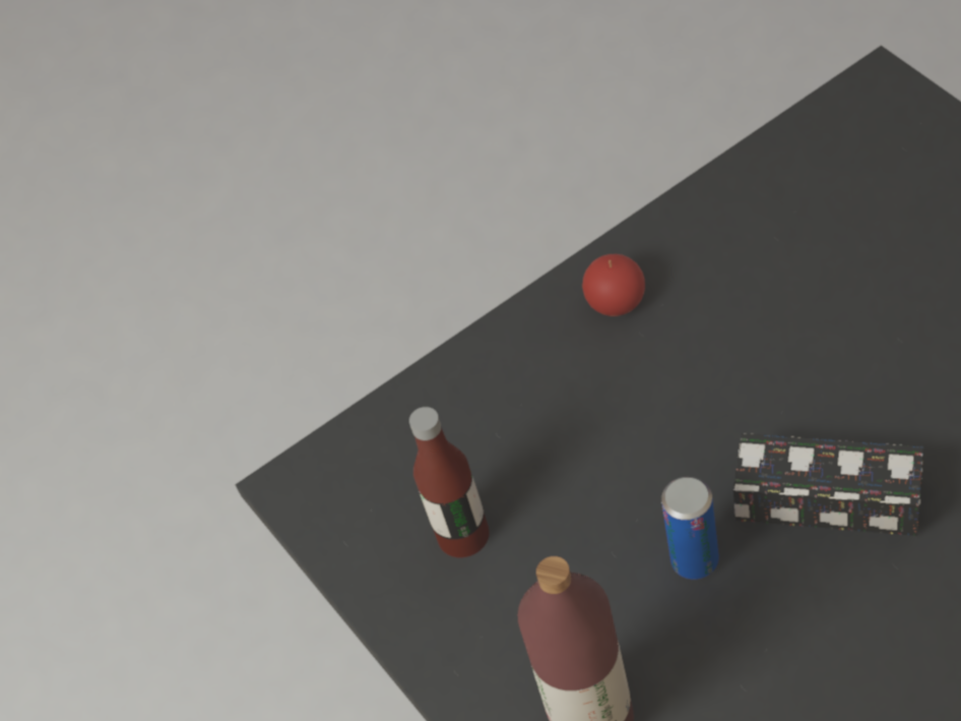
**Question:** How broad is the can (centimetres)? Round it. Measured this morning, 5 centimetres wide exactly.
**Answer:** 5 centimetres.

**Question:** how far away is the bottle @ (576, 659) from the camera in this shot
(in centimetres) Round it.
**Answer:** 160 centimetres.

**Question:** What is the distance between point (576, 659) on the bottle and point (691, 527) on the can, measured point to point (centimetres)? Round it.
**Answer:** 25 centimetres.

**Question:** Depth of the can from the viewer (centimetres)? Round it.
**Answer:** 179 centimetres.

